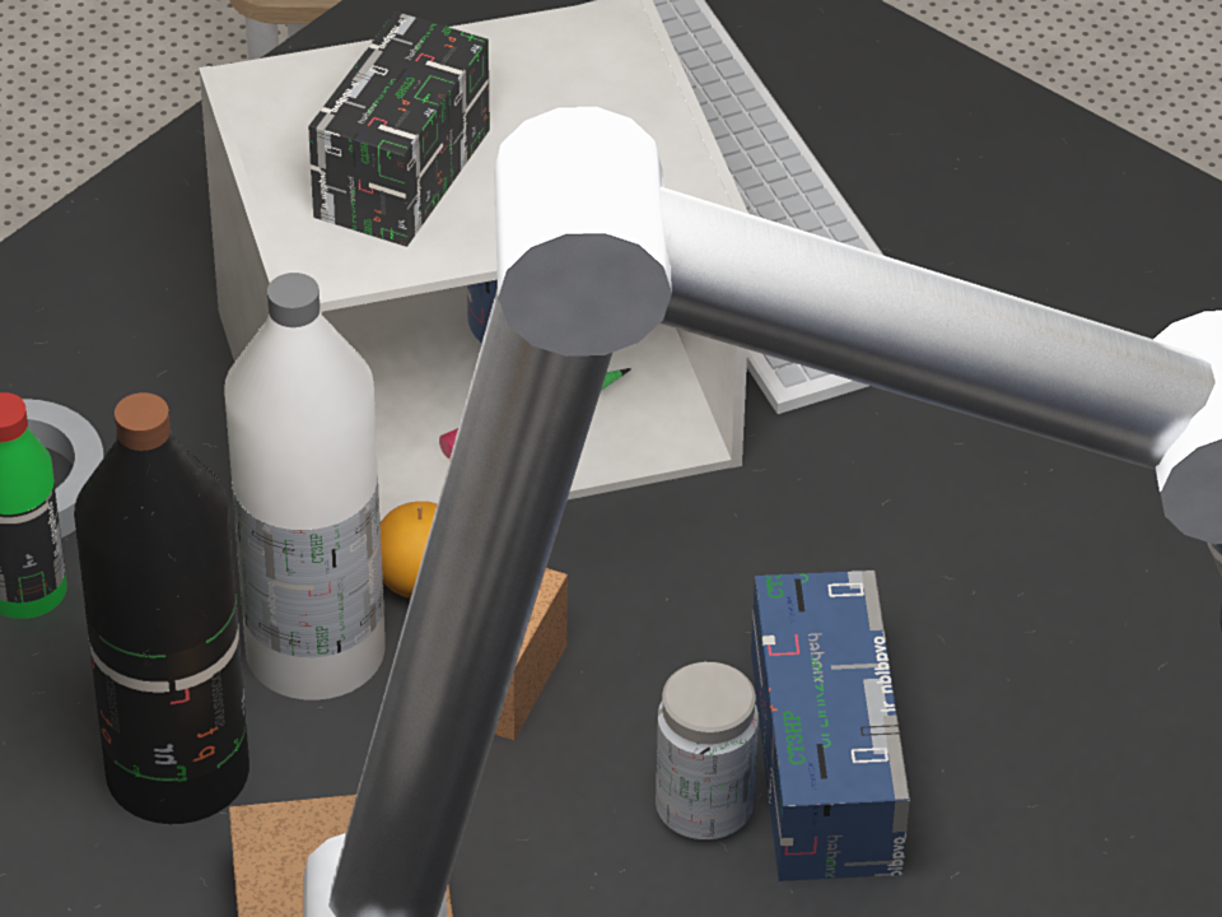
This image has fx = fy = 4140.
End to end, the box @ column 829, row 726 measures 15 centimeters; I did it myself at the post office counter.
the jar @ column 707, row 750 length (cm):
8
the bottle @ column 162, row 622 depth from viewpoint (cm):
181
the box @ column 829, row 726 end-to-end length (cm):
15
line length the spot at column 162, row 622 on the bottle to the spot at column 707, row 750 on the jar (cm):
25
